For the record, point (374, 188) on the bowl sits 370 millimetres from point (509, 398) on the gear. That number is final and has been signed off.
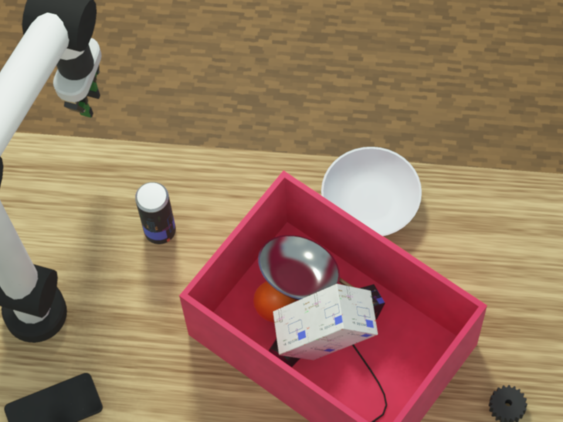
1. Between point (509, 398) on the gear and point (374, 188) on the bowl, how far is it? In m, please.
0.37
